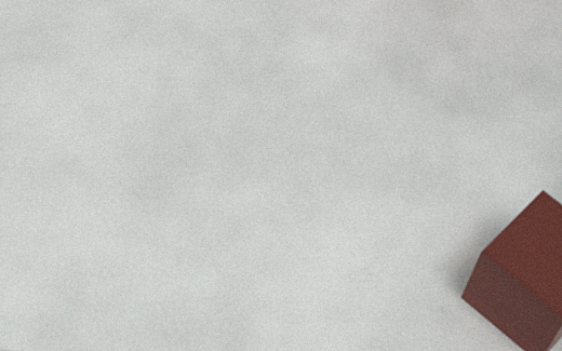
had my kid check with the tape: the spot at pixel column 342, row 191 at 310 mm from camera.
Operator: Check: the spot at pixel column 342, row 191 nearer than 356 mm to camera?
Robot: yes
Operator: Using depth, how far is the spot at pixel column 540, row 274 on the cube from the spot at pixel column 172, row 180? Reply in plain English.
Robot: The spot at pixel column 540, row 274 on the cube and the spot at pixel column 172, row 180 are 98 mm apart.
